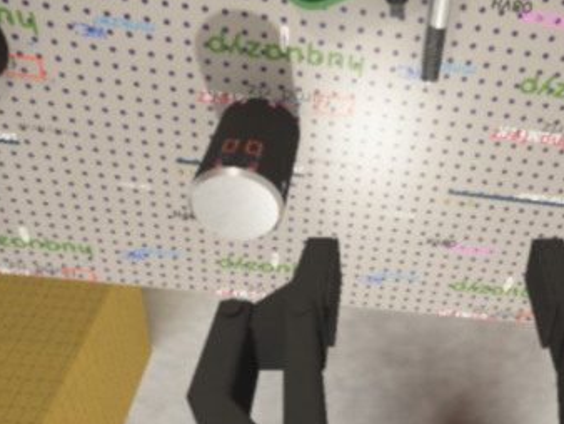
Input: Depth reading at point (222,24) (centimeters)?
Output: 44.9 centimeters.
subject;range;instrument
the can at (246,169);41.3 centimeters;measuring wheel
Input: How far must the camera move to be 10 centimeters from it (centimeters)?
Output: 31.3 centimeters.
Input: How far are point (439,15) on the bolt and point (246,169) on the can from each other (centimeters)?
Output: 18.8 centimeters.
